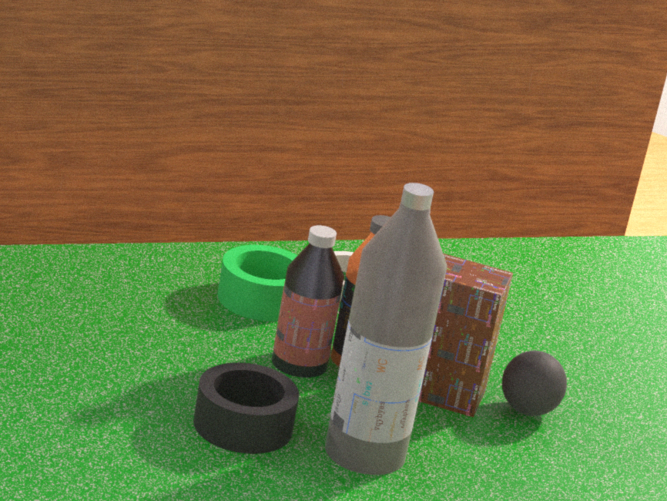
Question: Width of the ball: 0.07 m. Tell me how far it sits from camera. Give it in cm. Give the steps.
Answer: Actual size ≈ 7.0 cm, as given
Opposite edges: (501, 383), (566, 383)
Apparent size = 566 - 501 = 65 px
Focal length ≈ 1790 px
Depth = focal length * actual size / apparent size = 1790 * 7.0 / 65 = 192.8 cm
